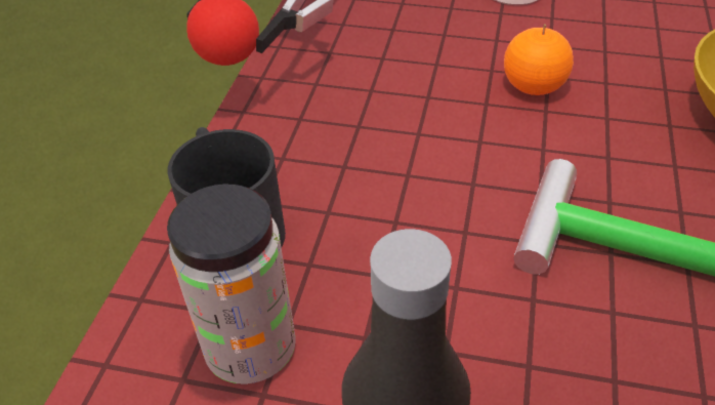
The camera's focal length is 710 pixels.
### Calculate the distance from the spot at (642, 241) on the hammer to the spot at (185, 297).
34.2 cm.

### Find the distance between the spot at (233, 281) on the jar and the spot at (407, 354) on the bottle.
15.5 cm.

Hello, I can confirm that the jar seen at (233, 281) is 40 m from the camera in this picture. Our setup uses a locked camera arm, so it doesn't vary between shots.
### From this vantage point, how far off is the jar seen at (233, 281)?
I think there's been a mix-up: it looks like 40.4 cm, not 40 m.

